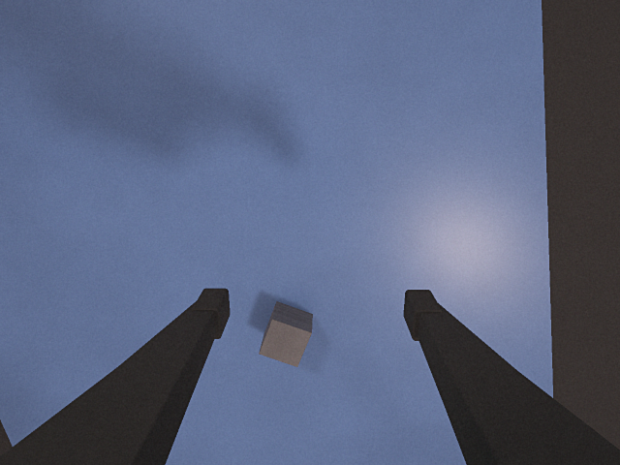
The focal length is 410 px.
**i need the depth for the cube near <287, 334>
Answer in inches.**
Roughly 10.1 inches from the viewpoint.

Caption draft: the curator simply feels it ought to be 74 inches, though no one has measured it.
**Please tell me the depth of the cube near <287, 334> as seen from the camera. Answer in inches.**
10.1 inches, roughly.

